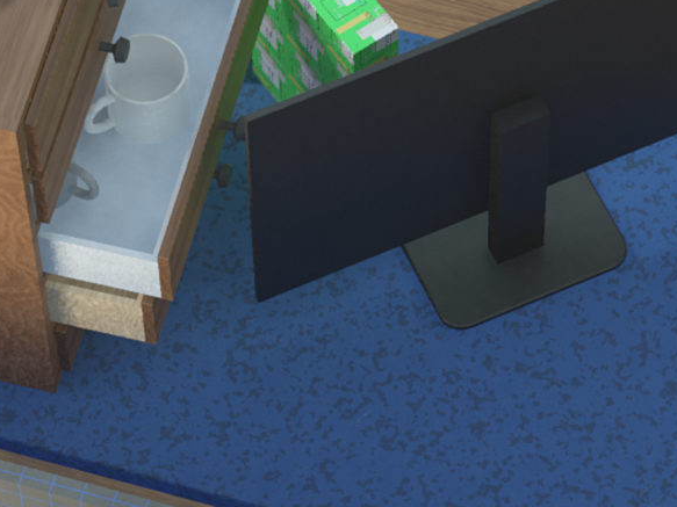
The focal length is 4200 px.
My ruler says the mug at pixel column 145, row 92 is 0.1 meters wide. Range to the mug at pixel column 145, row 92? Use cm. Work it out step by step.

Physical size = 10.0 cm, as given
Edges: (104, 77), (191, 106)
Apparent size = sqrt((191 - 104)^2 + (106 - 77)^2) = 92 px
Distance = focal length * physical size / apparent size = 4200 * 10.0 / 92 = 456.5 cm
